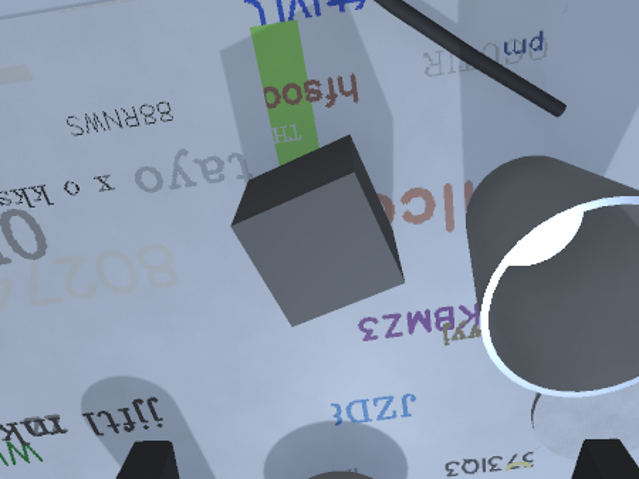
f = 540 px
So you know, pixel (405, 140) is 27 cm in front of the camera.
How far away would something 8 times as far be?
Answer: 216 cm
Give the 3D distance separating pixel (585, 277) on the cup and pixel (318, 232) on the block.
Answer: 14.2 cm
